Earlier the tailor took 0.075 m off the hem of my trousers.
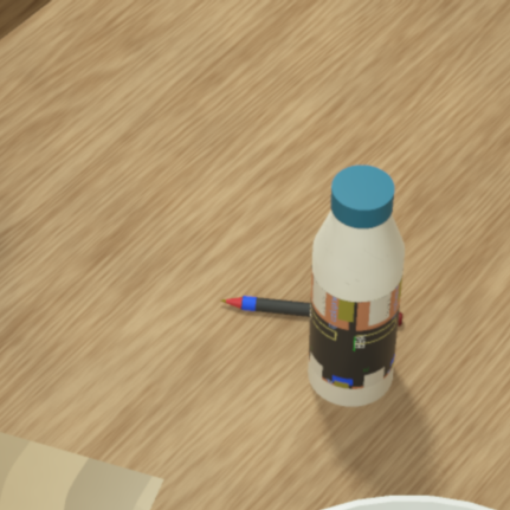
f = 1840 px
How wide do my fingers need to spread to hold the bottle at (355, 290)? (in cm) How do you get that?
Distance from the camera ≈ 90.6 cm
Opposite edges: (312, 283), (400, 288)
Apparent size = √((400 − 312)² + (288 − 283)²) = 88 px
True size = distance from the camera × apparent size / focal length = 90.6 × 88 / 1840 = 4.3 cm
